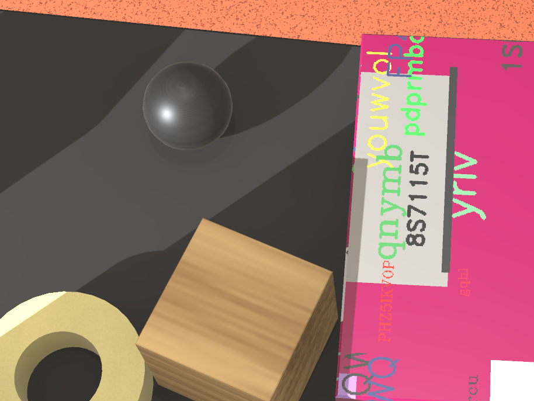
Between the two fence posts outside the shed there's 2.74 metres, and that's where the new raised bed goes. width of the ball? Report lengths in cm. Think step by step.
Distance ~ 52.8 cm
Opposite edges: (142, 105), (232, 105)
Span in the image = 232 - 142 = 90 px
Focal length ~ 1350 px
Actual span = distance * span in the image / focal length = 52.8 * 90 / 1350 = 3.5 cm
